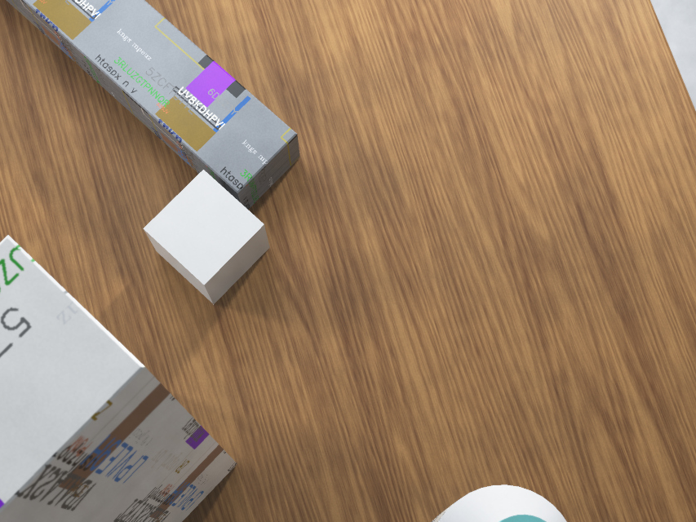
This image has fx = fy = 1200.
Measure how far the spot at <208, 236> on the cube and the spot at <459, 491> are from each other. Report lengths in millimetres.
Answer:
About 184 mm.
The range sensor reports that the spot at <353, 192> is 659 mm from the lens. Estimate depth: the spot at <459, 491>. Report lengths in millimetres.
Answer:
617 mm.
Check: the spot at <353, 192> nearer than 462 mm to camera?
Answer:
nope
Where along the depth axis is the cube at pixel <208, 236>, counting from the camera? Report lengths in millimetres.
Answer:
The camera is 607 mm from the cube at pixel <208, 236>.
